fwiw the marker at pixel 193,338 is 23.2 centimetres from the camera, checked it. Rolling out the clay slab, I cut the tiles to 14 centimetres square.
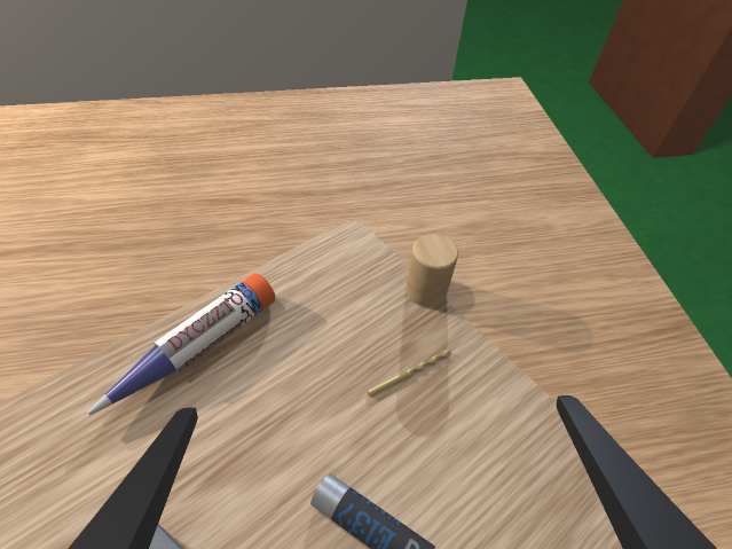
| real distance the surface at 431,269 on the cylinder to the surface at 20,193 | 25.7 centimetres |
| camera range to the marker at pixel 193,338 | 23.2 centimetres |
